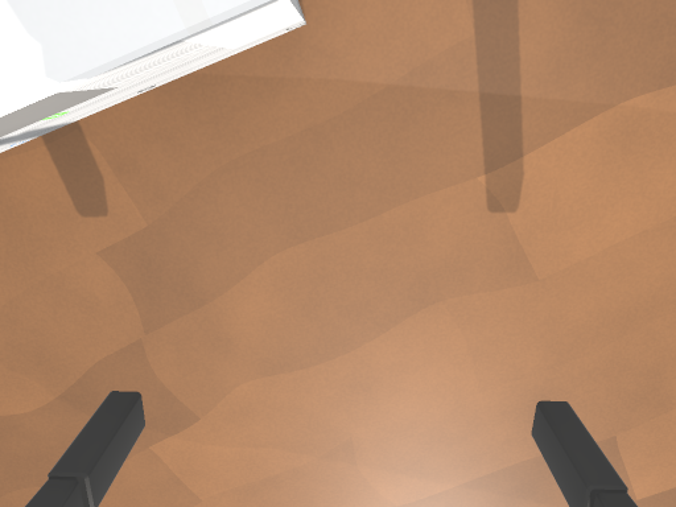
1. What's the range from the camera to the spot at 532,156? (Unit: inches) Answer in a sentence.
Measured from the camera, the spot at 532,156 is 4.6 inches away.
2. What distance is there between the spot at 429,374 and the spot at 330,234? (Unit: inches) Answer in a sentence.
The vector from the spot at 429,374 to the spot at 330,234 has a length of 2 inches.
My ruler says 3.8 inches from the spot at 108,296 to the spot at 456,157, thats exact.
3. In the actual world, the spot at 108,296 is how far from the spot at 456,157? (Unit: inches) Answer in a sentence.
A straight line from the spot at 108,296 to the spot at 456,157 would be 3.8 inches long.
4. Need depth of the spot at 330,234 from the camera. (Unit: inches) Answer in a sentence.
The spot at 330,234 is at a depth of 4.9 inches.
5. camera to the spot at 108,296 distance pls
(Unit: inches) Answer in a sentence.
The camera is separated from the spot at 108,296 by 5.1 inches.
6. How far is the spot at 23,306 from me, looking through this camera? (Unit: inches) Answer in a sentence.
The camera sees the spot at 23,306 at a depth of 5.2 inches.
